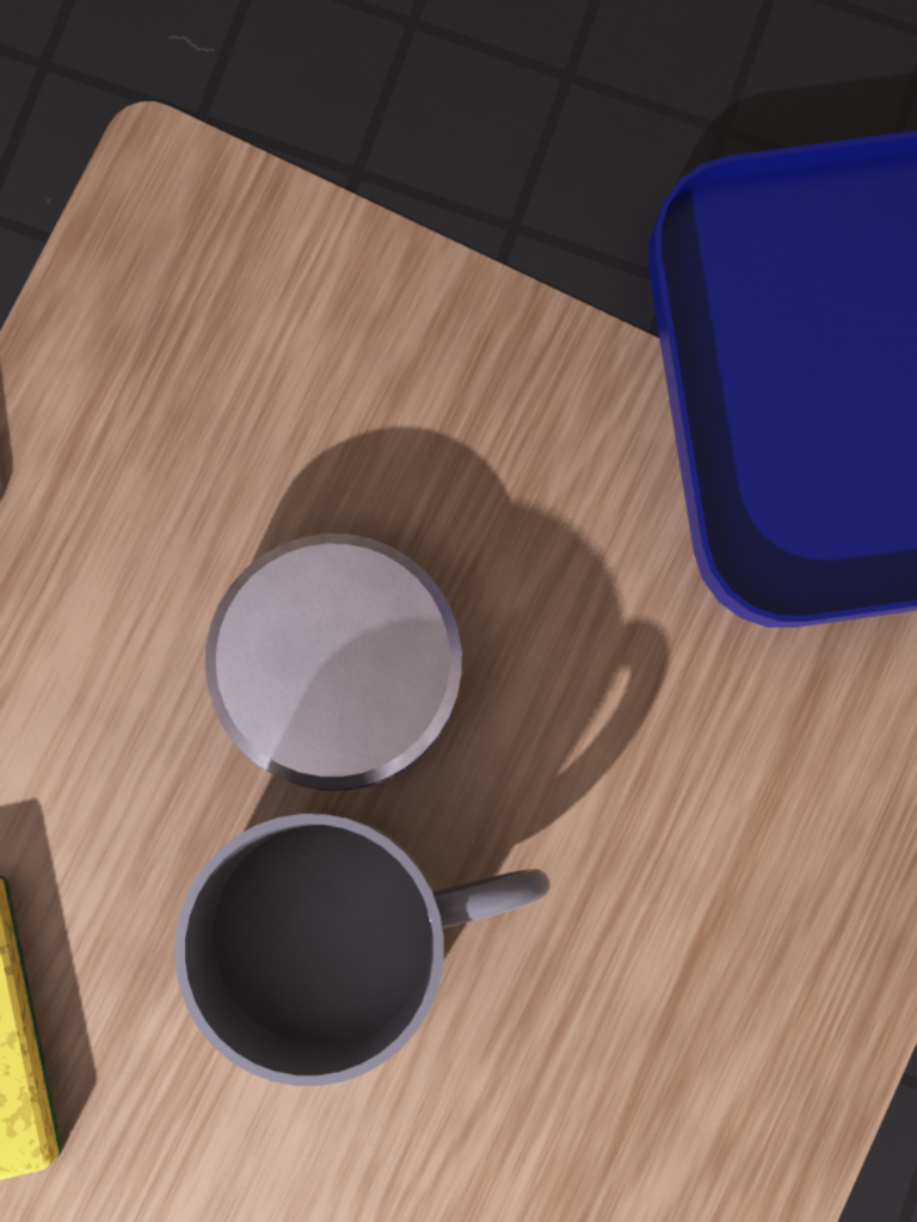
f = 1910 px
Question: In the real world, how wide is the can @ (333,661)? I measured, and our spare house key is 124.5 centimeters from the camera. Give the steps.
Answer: Distance from the camera ≈ 62.9 cm
Endpoints: (205, 662), (461, 662)
Size in the image = 461 - 205 = 256 px
Physical size = distance from the camera × size in the image / focal length = 62.9 × 256 / 1910 = 8.4 cm
